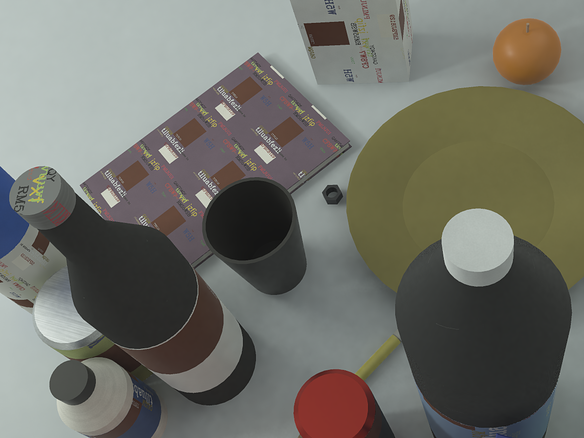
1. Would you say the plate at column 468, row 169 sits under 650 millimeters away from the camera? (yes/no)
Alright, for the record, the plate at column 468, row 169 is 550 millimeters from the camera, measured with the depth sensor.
yes
